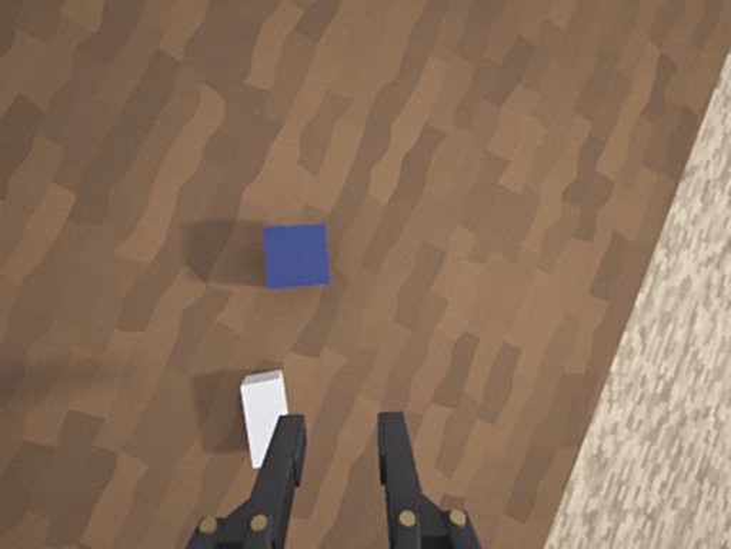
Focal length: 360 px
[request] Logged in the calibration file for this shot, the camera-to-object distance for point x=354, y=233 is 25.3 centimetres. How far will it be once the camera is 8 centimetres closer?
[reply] That would be 17.3 centimetres.
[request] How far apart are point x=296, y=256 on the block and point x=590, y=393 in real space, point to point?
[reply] 25.2 centimetres
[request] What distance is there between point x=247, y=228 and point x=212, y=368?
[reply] 9.4 centimetres
